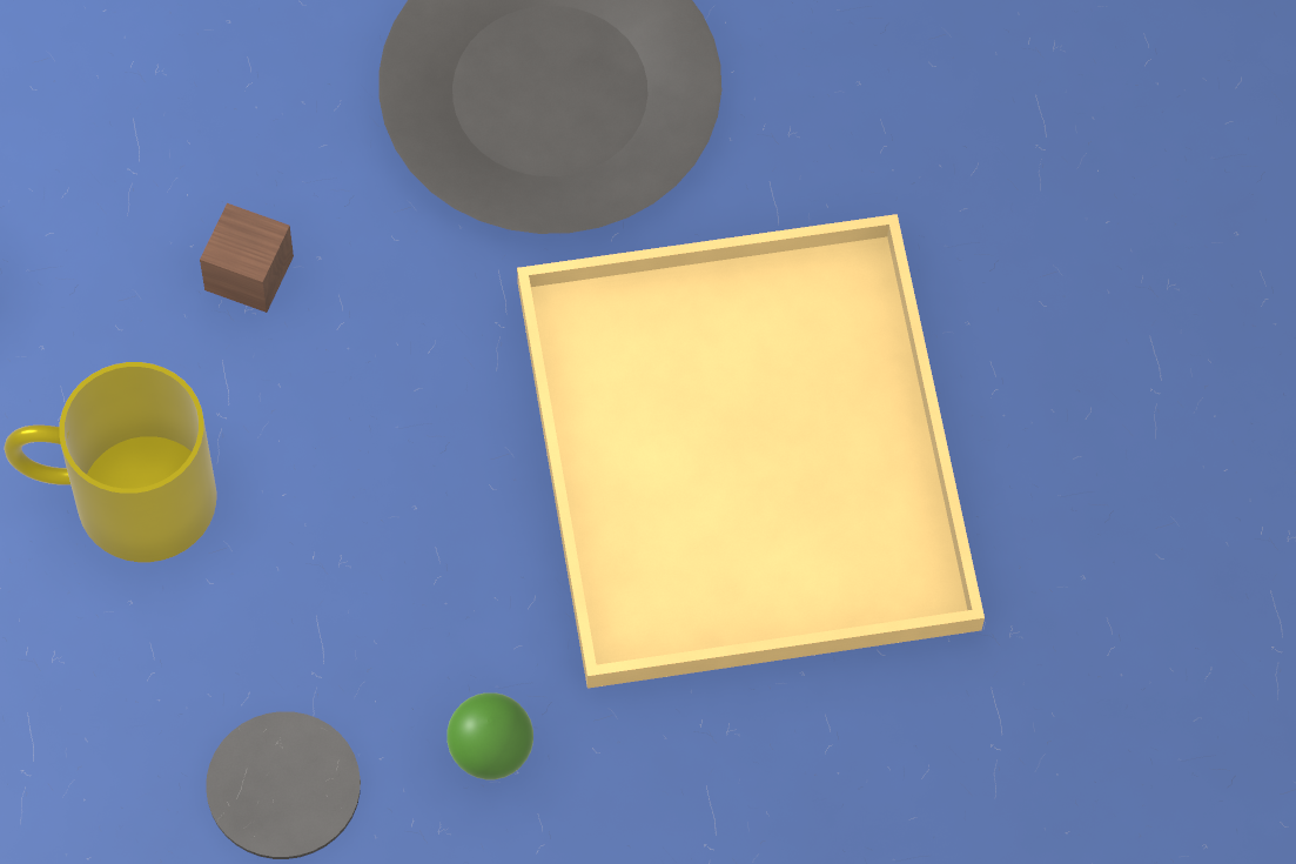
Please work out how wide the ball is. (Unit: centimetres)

~5cm

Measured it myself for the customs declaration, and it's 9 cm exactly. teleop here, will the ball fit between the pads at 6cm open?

no

